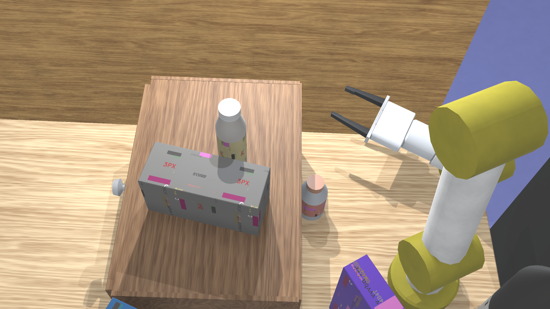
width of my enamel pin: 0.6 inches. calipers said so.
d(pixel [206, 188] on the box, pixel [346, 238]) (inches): 14
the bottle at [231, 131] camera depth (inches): 29.8
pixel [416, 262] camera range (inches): 32.5
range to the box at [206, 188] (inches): 28.8
